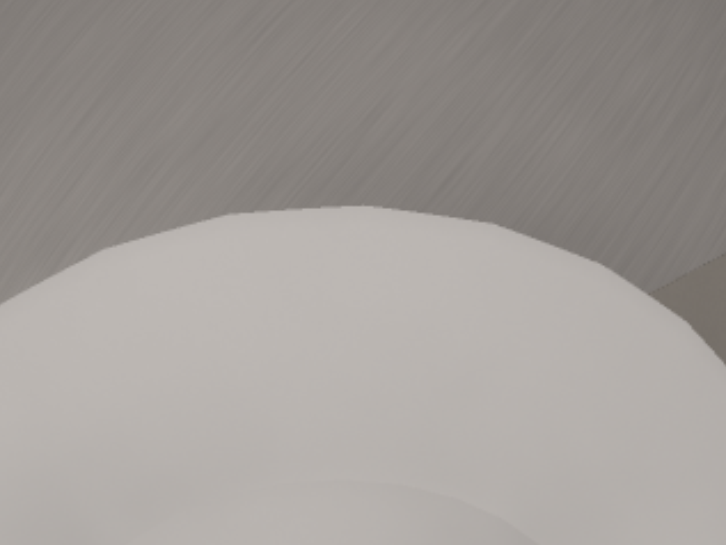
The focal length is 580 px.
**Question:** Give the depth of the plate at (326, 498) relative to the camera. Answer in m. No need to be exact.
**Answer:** 0.1 metres

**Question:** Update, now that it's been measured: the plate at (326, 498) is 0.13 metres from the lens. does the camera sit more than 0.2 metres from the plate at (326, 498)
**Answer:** no

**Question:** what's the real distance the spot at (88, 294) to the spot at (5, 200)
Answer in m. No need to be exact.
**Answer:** 0.05 metres

